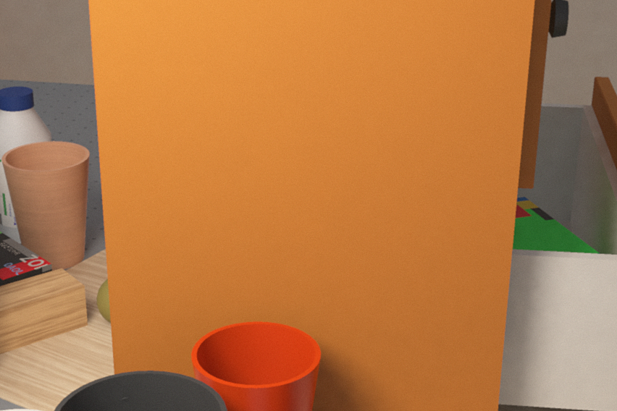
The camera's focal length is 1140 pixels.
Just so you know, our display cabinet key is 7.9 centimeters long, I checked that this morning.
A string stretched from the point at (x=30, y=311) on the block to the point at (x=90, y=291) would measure 9.1 centimeters.
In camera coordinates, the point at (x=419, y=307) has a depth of 69.3 centimeters.
